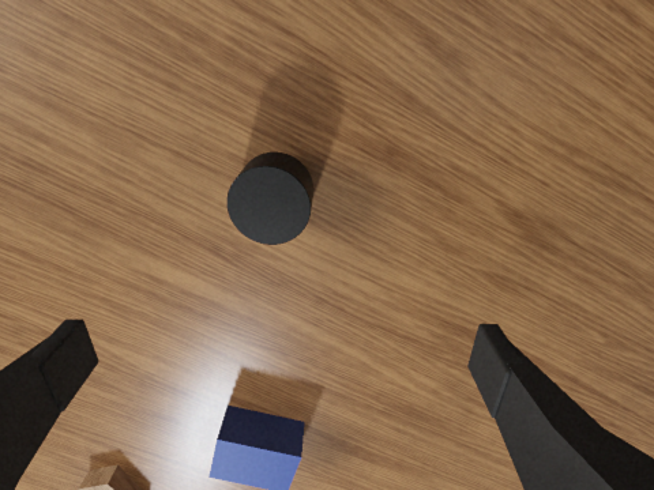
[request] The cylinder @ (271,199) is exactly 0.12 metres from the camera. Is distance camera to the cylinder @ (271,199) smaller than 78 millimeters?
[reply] no
